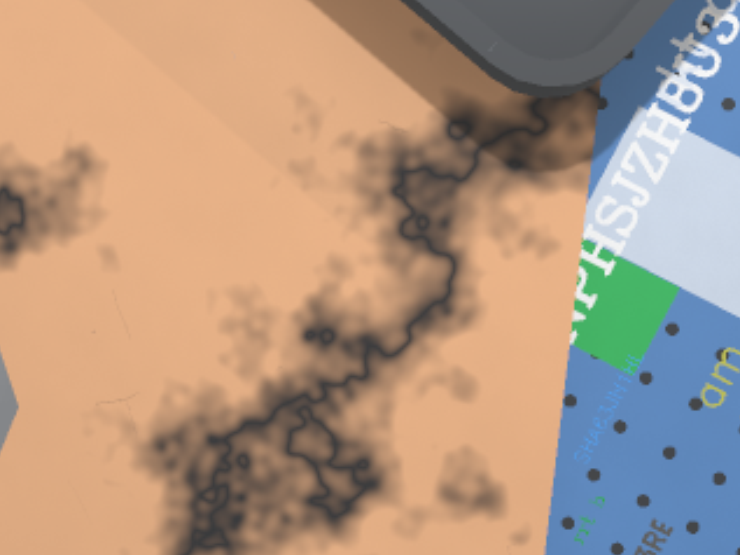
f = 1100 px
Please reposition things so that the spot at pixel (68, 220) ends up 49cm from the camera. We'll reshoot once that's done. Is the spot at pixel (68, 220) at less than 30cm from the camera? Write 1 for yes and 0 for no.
0
